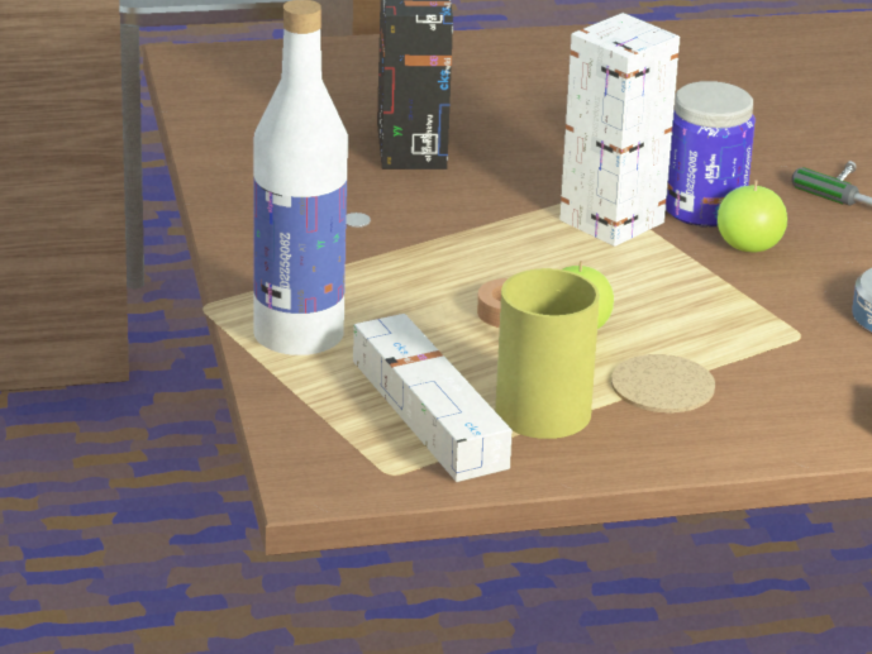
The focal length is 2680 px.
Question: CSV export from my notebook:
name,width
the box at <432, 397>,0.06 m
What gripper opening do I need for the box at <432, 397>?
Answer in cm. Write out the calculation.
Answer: Actual span ≈ 6.0 cm (as stated)
Answer: 6.0 cm
